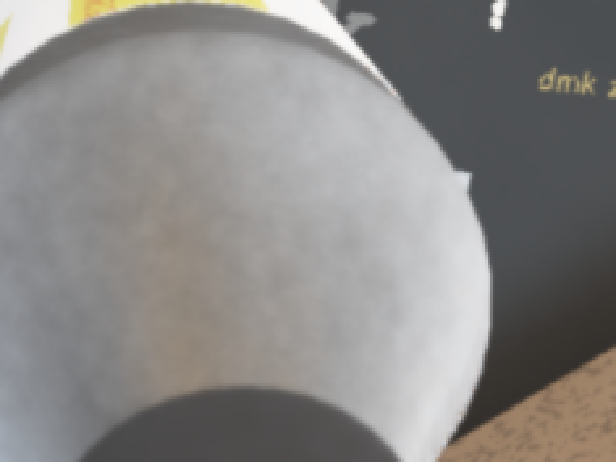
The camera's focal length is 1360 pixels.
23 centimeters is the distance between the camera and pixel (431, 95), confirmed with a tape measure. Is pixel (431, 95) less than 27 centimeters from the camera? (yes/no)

Yes

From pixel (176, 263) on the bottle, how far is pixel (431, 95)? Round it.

Straight line: 14 centimeters.

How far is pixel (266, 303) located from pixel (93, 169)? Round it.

I get 2 centimeters.

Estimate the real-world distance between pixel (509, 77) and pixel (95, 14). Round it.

12 centimeters

